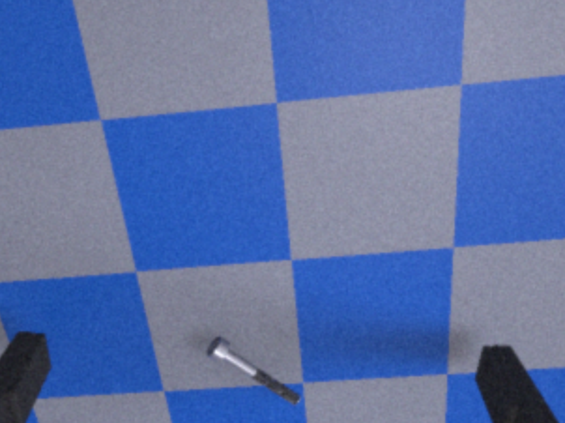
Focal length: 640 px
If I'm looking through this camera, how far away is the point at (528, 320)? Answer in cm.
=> 14.8 cm
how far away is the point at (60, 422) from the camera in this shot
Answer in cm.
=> 16.3 cm
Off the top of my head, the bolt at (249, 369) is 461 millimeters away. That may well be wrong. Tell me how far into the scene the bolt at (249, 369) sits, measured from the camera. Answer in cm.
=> 15 cm
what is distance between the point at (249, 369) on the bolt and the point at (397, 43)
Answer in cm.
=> 7.9 cm
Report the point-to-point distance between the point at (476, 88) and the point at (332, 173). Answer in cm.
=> 3.2 cm
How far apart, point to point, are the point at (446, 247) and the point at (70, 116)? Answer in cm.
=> 8.3 cm
